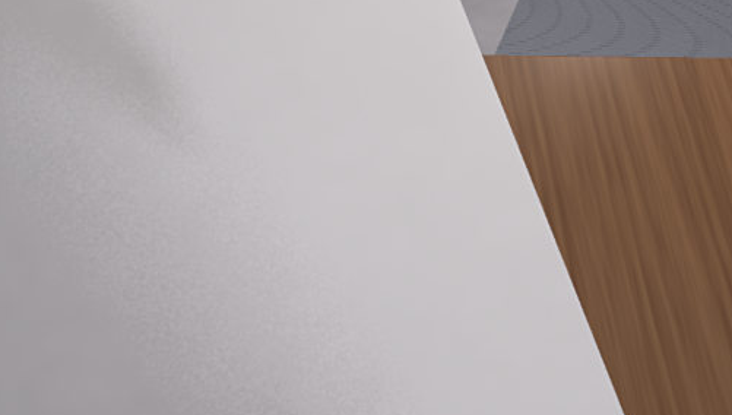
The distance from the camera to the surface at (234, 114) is 26cm.
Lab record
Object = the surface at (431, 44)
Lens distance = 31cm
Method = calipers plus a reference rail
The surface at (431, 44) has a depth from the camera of 31cm.
